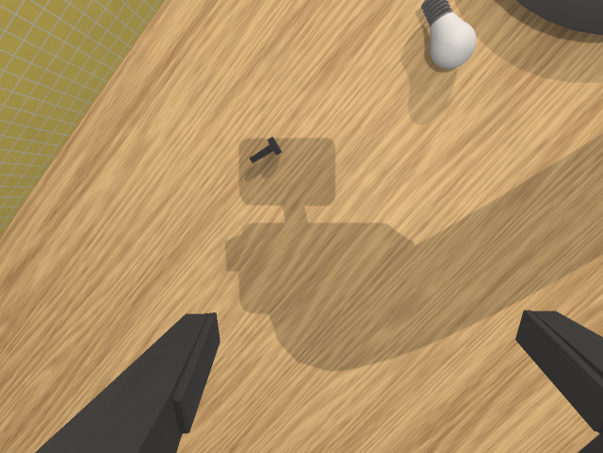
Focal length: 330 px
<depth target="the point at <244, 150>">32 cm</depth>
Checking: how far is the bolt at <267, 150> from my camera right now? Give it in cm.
31 cm
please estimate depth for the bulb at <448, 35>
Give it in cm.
26 cm
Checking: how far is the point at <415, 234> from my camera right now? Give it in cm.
31 cm
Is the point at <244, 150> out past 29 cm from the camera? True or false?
true
